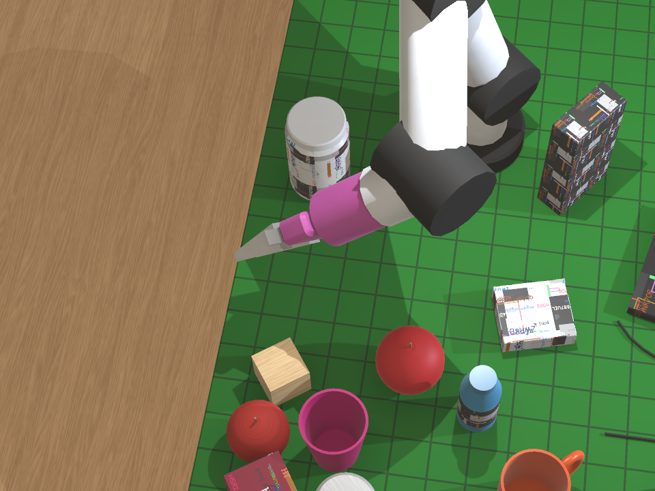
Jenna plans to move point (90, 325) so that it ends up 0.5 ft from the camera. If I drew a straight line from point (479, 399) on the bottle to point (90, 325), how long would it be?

about 4.1 ft

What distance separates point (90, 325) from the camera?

about 8.3 ft

